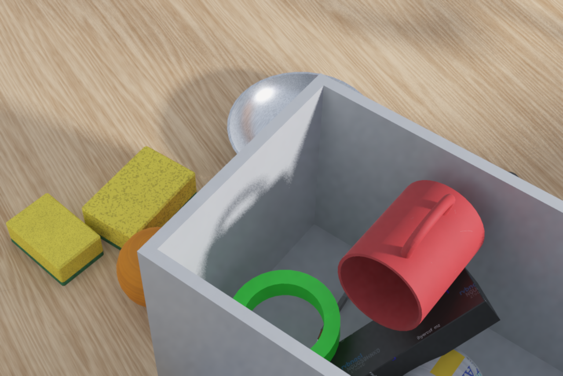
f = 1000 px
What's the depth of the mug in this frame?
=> 821 millimetres
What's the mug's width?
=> 83 millimetres
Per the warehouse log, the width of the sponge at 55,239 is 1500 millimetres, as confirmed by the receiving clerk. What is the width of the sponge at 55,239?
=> That 1500 millimetres doesn't fit this picture. I'd estimate 64 millimetres.
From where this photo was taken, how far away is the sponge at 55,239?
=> 1047 millimetres
